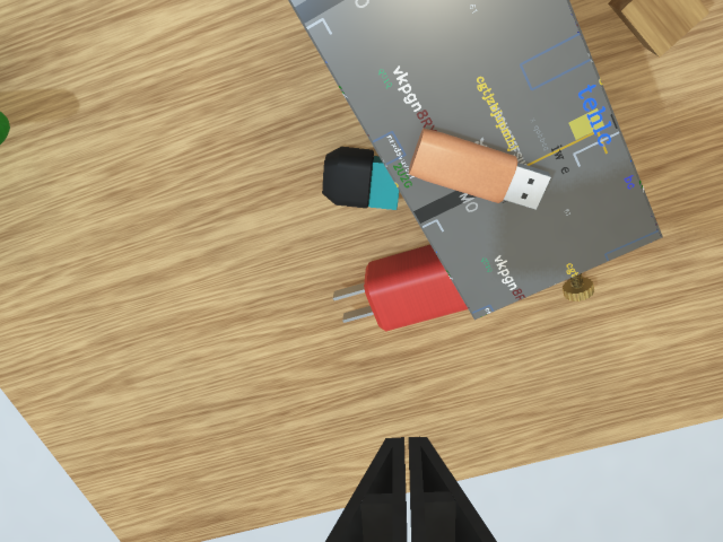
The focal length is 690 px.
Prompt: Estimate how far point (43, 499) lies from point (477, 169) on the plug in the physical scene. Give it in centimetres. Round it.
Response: 34cm

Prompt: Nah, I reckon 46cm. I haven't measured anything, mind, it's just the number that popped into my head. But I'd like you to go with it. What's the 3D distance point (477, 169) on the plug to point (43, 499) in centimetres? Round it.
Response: 34cm

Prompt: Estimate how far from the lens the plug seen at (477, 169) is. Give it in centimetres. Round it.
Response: 21cm

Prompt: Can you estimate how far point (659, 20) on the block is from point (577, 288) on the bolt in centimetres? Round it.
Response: 12cm

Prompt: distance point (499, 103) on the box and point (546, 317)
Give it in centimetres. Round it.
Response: 15cm

